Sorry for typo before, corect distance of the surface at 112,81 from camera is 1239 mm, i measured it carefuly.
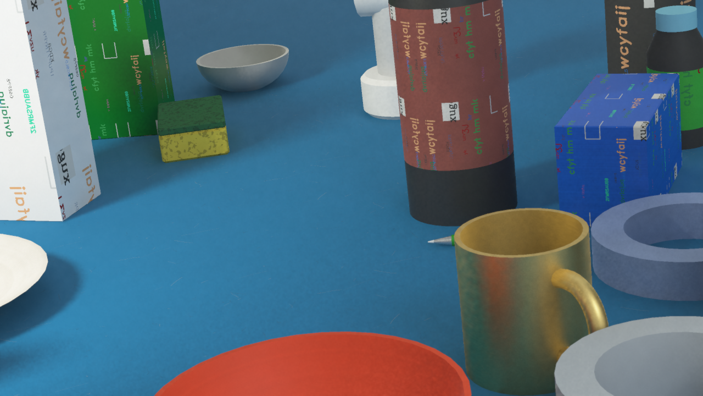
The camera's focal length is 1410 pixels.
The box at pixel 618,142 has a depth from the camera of 901 mm.
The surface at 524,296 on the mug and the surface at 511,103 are 541 mm apart.
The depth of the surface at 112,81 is 1239 mm.
